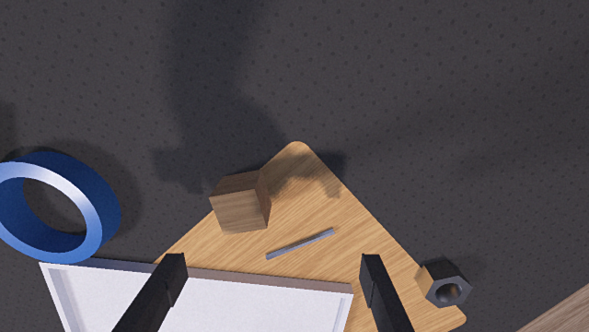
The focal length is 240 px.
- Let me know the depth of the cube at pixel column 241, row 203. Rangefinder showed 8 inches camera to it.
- 8 inches
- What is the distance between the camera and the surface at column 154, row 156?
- 9 inches
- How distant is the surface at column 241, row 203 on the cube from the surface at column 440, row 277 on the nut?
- 9 inches
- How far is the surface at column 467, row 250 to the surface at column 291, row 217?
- 8 inches
